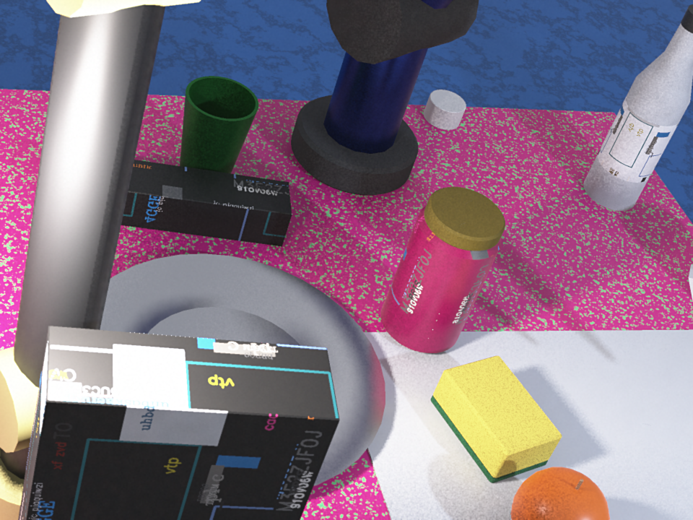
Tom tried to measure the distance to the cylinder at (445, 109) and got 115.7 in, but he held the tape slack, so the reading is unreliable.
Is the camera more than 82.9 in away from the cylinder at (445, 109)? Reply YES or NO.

NO

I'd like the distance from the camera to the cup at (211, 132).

44.9 in

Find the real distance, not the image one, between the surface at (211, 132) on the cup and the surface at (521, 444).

15.6 in

